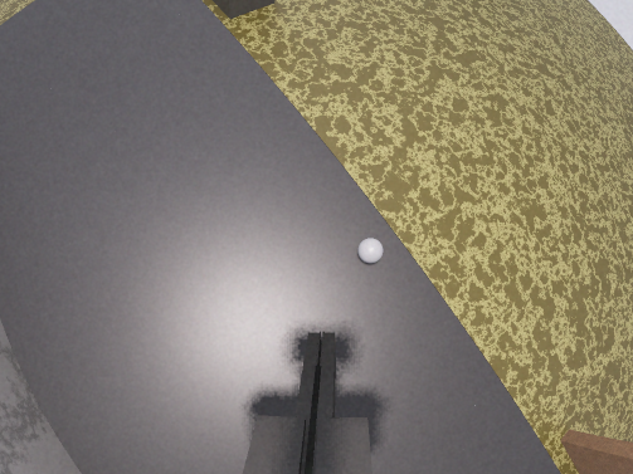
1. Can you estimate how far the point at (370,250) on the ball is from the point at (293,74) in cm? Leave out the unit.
131.1
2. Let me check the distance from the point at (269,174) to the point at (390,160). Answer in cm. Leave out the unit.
104.3
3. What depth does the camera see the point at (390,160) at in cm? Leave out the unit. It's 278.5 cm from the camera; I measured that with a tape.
278.5
